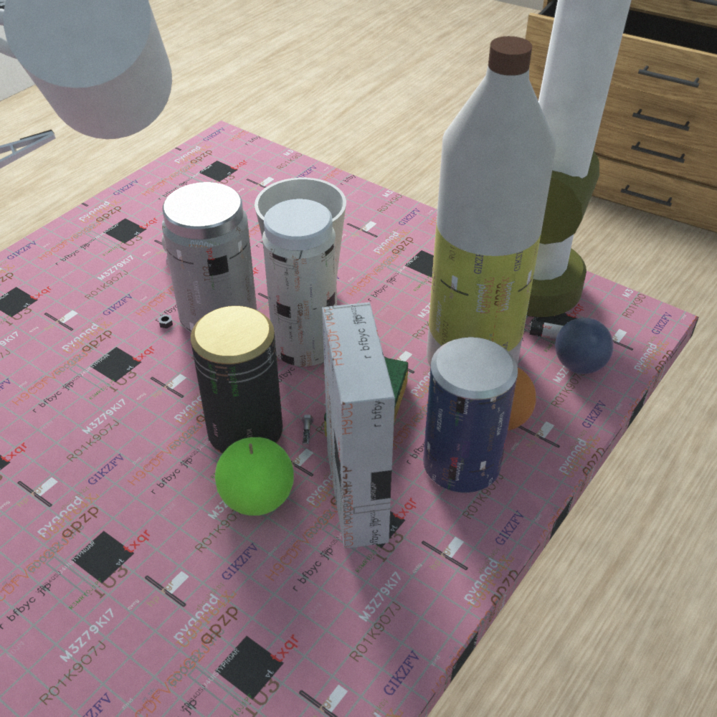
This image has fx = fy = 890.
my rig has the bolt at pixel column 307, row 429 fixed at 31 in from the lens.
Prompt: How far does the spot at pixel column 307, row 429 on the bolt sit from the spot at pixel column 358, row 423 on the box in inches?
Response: 7.5

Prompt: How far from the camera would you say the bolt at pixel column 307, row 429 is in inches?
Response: 31

